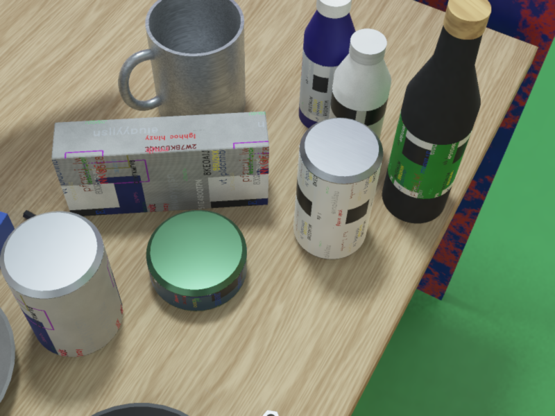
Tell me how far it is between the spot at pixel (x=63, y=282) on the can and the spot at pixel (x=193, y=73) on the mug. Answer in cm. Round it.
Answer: 24 cm
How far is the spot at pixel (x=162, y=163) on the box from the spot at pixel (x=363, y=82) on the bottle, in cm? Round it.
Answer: 18 cm
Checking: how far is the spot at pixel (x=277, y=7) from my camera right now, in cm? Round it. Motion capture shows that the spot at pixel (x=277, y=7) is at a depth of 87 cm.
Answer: 87 cm
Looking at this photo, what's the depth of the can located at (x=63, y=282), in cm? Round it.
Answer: 54 cm
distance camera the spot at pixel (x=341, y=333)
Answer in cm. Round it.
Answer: 65 cm
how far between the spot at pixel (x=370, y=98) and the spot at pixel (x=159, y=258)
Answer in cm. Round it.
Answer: 22 cm
